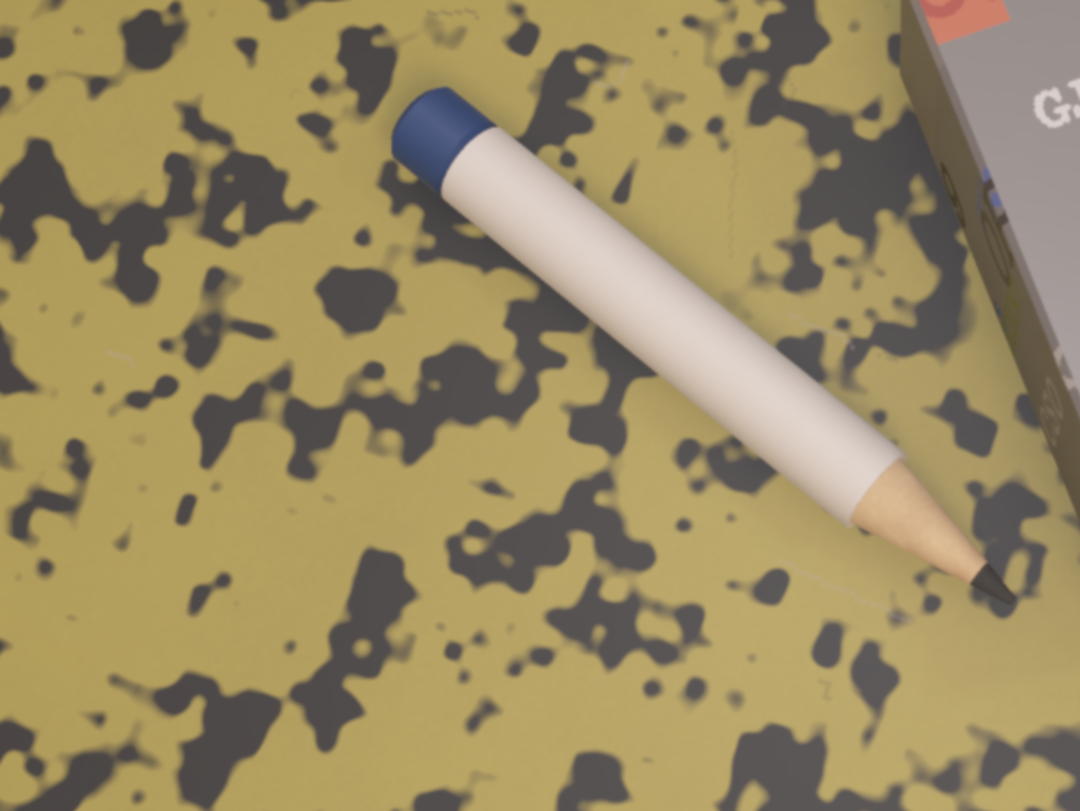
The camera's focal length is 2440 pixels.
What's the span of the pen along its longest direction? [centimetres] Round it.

9

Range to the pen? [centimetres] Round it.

27

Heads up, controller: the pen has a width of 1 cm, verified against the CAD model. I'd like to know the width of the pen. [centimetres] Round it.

1

